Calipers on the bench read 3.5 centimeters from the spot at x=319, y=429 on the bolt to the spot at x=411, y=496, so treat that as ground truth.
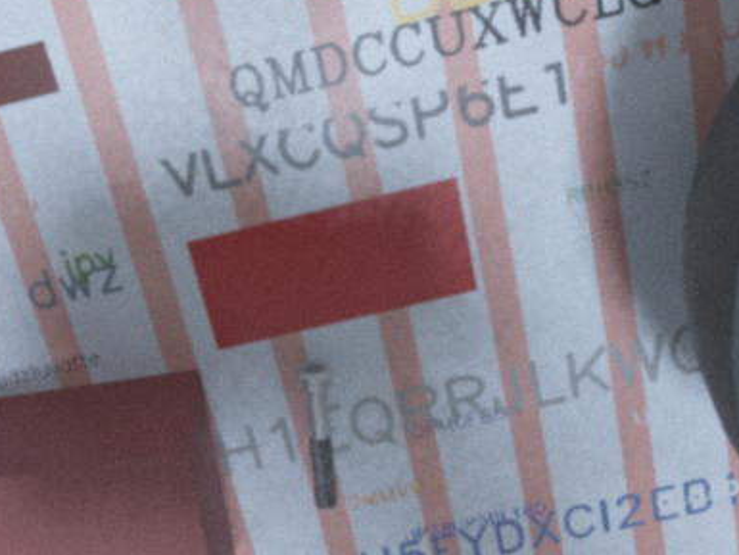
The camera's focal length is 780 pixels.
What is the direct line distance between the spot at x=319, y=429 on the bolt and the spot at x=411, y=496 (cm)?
Between the spot at x=319, y=429 on the bolt and the spot at x=411, y=496, the distance is 3.5 centimeters.
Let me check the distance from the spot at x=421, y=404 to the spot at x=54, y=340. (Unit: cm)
Between the spot at x=421, y=404 and the spot at x=54, y=340, the distance is 9 centimeters.
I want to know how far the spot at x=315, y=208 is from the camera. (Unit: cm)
The distance between the lens and the spot at x=315, y=208 is 17.5 centimeters.
